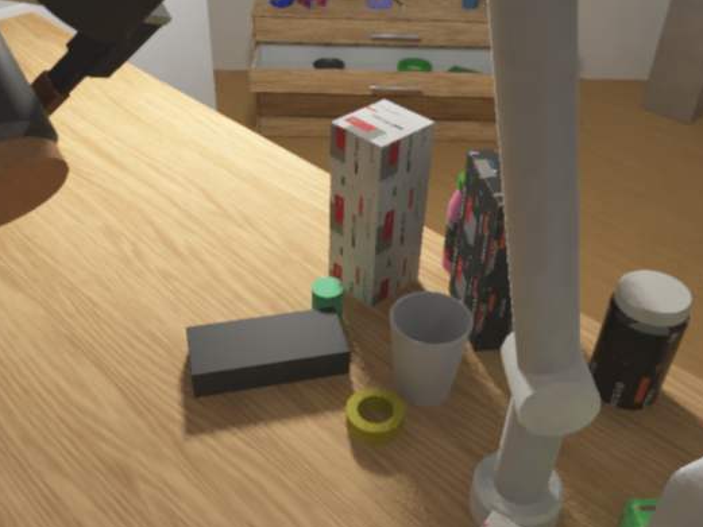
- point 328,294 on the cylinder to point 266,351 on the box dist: 9.1 centimetres
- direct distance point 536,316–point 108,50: 28 centimetres
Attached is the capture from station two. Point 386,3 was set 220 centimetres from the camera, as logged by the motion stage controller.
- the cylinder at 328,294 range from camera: 69.2 centimetres
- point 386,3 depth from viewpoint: 220 centimetres
